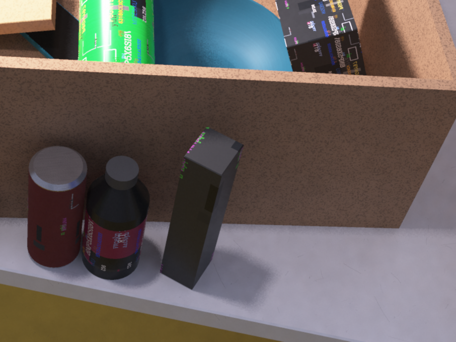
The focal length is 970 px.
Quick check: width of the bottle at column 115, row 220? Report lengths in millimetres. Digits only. 58
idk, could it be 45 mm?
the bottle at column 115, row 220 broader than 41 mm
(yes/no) Yes
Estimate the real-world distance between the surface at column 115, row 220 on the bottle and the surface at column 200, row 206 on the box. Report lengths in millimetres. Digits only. 81
